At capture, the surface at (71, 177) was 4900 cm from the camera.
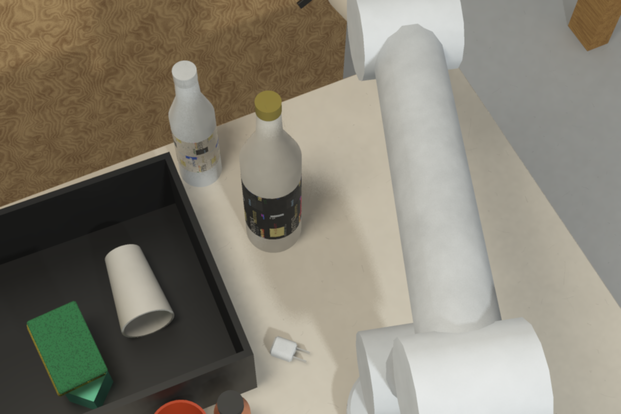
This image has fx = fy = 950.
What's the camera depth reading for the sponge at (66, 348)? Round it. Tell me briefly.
The camera is 112 cm from the sponge at (66, 348).

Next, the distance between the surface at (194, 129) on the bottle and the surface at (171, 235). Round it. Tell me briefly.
Straight line: 17 cm.

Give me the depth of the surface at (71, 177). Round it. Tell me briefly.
4900 cm can't be right. It looks like about 191 cm.

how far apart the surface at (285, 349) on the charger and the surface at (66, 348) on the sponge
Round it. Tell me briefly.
roughly 27 cm

